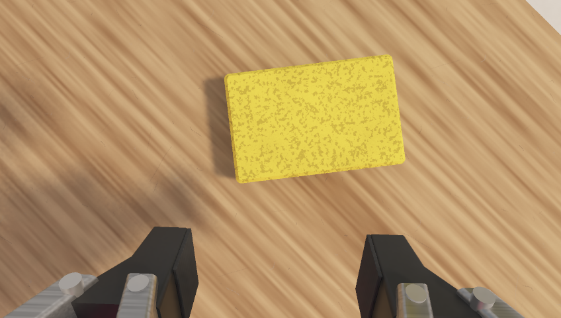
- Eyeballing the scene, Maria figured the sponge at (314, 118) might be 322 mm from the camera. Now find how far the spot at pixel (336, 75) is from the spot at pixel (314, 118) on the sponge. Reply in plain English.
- Roughly 29 mm.
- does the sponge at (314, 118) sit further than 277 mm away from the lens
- no
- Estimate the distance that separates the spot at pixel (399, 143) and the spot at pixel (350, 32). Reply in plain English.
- It comes to 86 mm.
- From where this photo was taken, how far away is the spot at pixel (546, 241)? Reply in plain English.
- The camera is 228 mm from the spot at pixel (546, 241).
